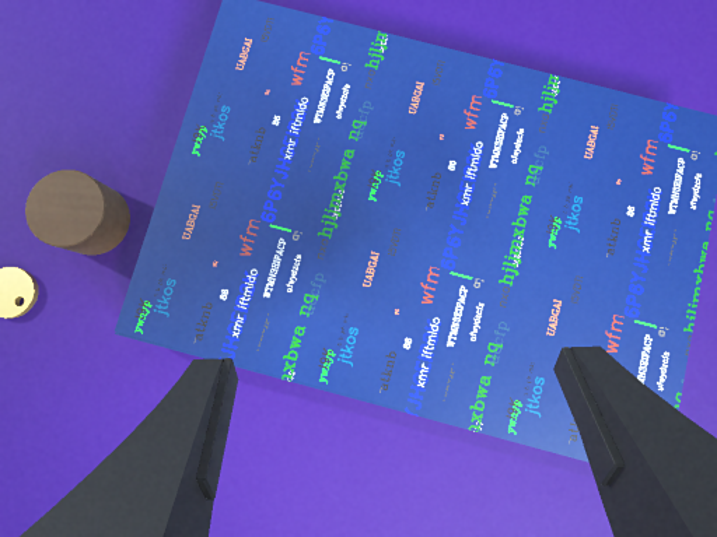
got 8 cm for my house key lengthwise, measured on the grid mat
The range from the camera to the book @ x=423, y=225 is 18 cm.
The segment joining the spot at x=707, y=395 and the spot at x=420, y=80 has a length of 17 cm.
